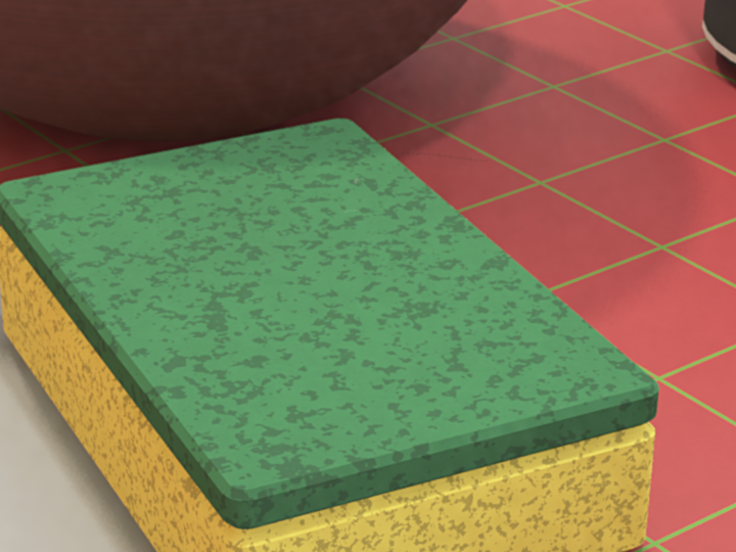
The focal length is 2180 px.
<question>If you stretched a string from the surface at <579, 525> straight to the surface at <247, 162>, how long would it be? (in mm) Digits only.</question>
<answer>90</answer>
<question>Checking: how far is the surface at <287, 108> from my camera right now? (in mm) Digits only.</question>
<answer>408</answer>
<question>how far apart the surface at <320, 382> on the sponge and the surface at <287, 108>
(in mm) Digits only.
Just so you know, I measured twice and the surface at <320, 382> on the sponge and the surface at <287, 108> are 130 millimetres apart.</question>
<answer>130</answer>
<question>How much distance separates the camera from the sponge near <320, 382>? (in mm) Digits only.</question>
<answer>300</answer>
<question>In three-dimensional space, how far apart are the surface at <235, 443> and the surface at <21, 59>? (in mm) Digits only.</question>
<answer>134</answer>
